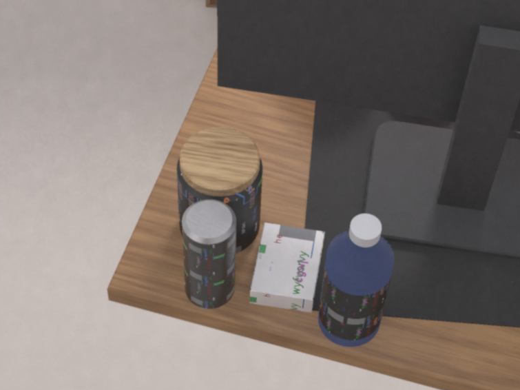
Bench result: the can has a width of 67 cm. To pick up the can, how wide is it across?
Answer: That 67 cm doesn't fit this picture. I'd estimate 5.1 cm.
